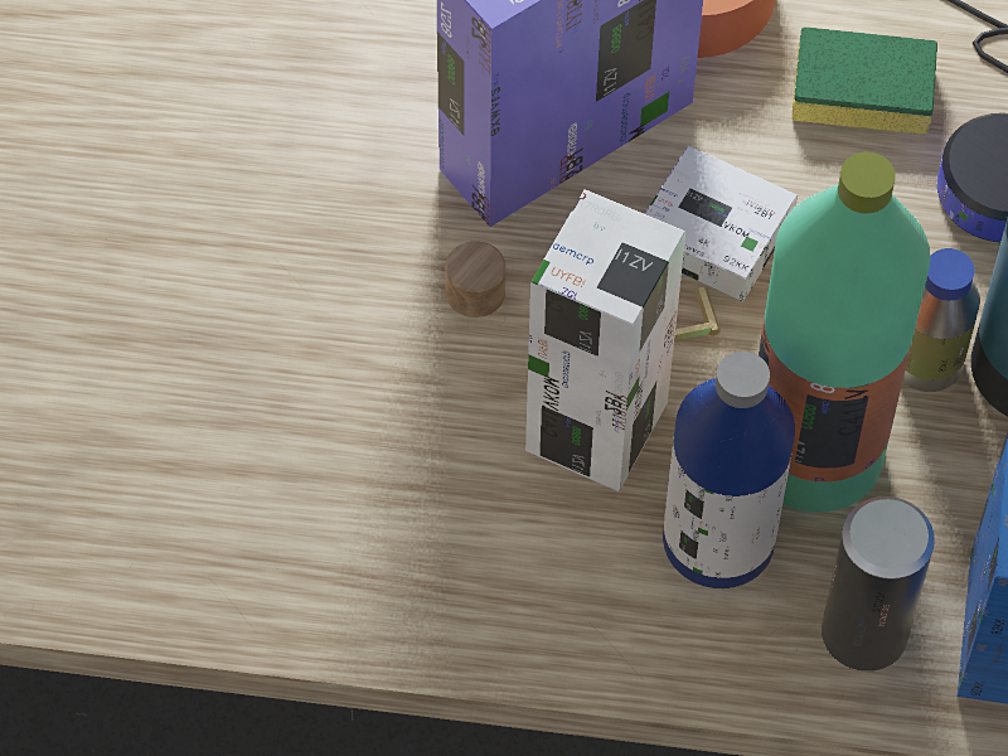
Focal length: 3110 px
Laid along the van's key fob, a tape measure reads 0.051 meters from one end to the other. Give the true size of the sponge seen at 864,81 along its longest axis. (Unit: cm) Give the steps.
Depth ~ 207.8 cm
Opposite edges: (795, 73), (934, 88)
Size in pixels = sqrt((934 - 795)**2 + (88 - 73)**2) = 140 px
Actual size = depth * size in pixels / focal length = 207.8 * 140 / 3110 = 9.4 cm
